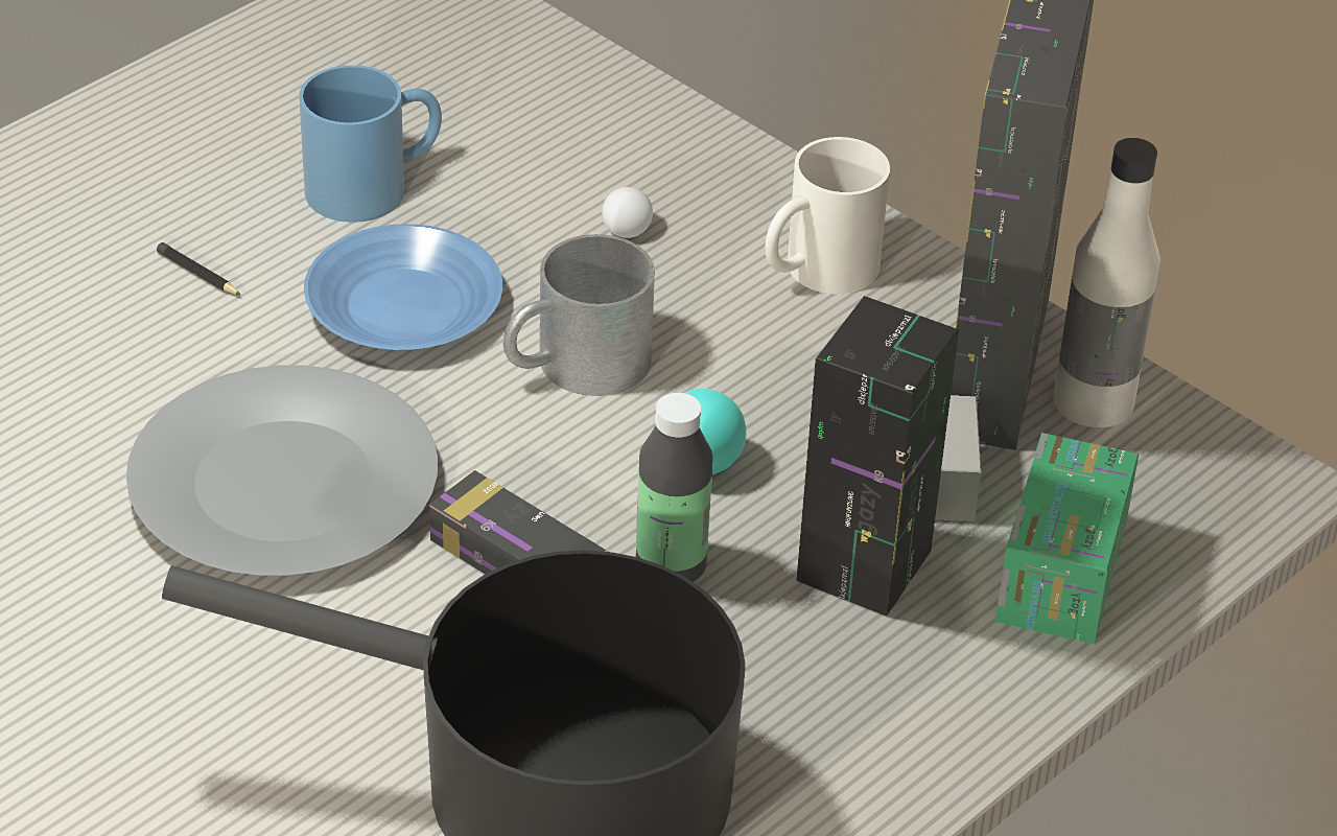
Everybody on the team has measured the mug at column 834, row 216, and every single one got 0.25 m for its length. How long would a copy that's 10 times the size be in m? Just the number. 2.5
